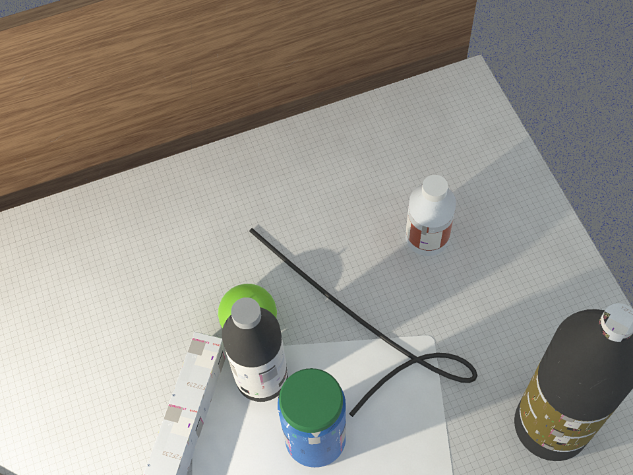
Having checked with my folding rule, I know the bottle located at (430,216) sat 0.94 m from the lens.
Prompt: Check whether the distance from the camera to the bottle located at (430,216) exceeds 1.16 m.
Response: Nope

